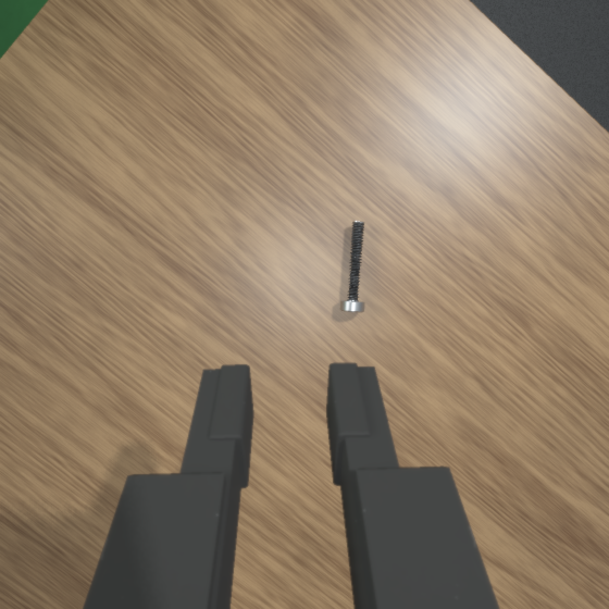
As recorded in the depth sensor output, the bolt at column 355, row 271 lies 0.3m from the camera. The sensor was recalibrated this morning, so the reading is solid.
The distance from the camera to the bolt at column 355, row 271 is 0.3m.
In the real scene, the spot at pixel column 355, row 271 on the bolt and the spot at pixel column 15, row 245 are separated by 0.245m, point to point.
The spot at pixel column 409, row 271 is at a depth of 0.313m.
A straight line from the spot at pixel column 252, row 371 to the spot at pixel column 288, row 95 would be 0.204m long.
